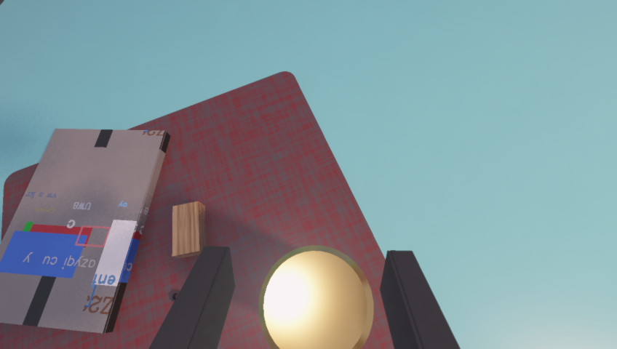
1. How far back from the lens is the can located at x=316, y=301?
16.2 cm
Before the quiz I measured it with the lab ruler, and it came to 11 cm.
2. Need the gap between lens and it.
11 cm
